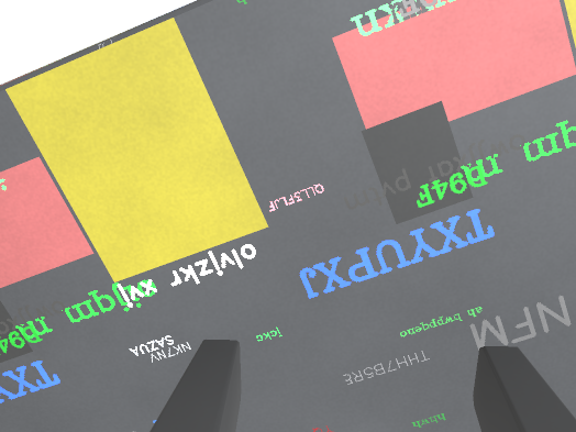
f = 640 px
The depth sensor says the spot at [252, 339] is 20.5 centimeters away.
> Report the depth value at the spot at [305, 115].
The camera is 17.6 centimeters from the spot at [305, 115].
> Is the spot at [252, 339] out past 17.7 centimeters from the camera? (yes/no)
yes
